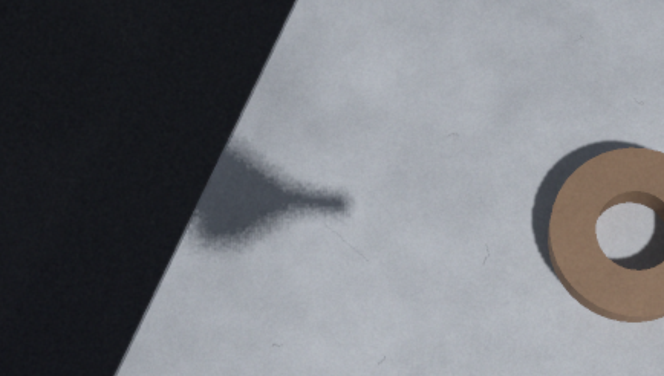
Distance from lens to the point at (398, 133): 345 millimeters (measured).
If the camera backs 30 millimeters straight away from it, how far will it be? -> It works out to 375 millimeters.
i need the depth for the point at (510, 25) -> That's 348 millimeters.
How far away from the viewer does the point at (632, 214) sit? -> It's 320 millimeters away.
